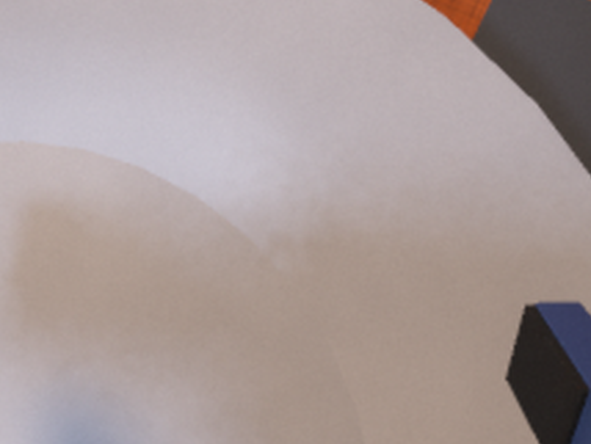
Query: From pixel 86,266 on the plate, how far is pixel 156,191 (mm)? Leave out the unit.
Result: 20
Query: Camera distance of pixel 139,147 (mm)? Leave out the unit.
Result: 127
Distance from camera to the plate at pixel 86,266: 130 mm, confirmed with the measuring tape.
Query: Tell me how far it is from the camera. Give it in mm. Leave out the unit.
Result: 130
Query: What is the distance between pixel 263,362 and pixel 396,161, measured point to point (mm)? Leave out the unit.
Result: 48
